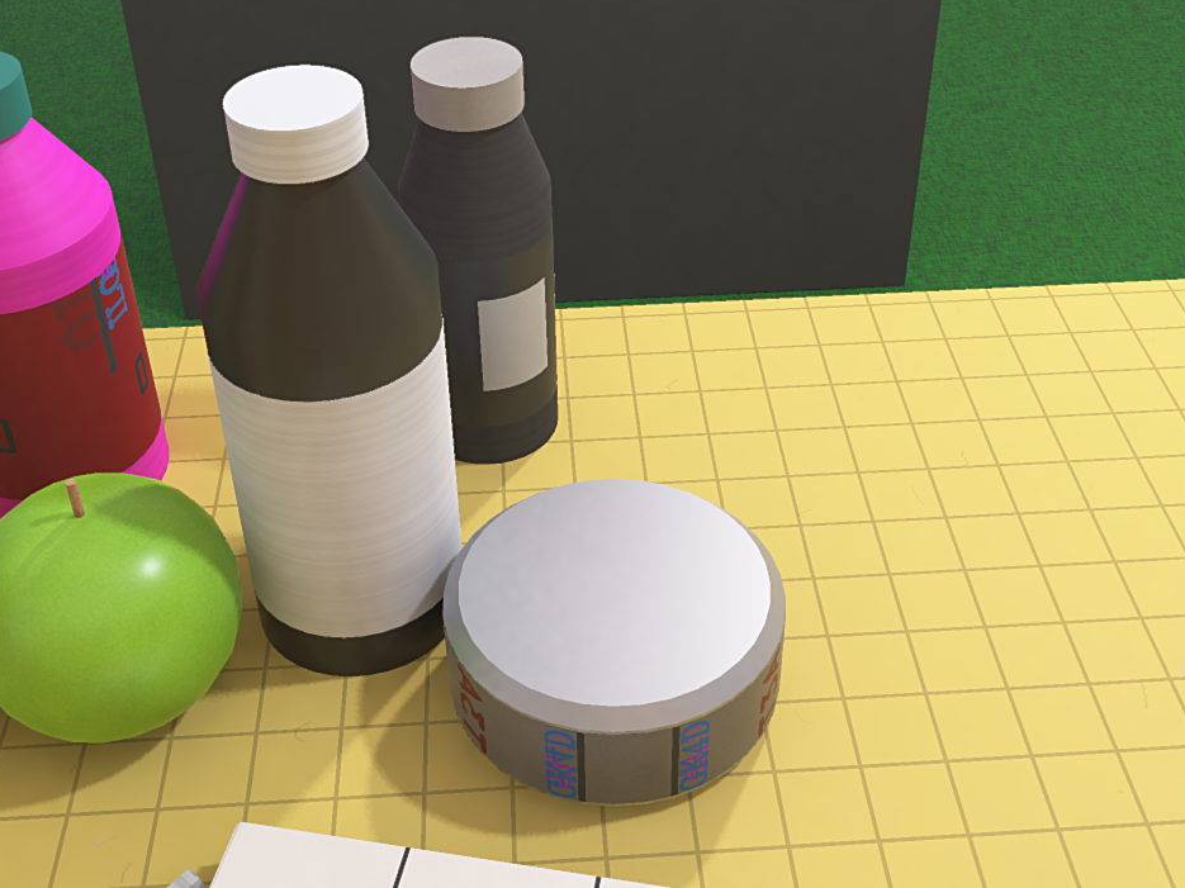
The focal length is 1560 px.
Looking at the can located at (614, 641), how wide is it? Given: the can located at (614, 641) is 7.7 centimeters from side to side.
7.7 centimeters
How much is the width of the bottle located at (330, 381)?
5.1 centimeters
